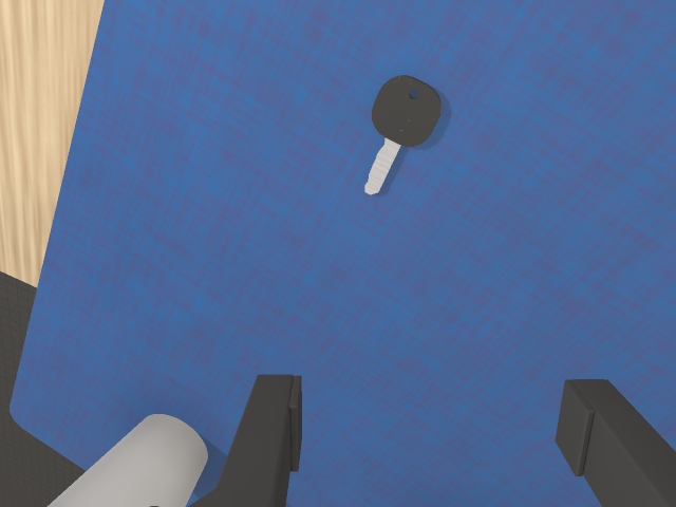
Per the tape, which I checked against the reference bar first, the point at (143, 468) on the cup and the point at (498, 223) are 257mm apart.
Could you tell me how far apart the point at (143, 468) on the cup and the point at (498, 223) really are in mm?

A straight line from the point at (143, 468) on the cup to the point at (498, 223) would be 257mm long.

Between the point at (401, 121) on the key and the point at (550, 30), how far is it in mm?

Taking depth into account, the point at (401, 121) on the key and the point at (550, 30) are 65mm apart.

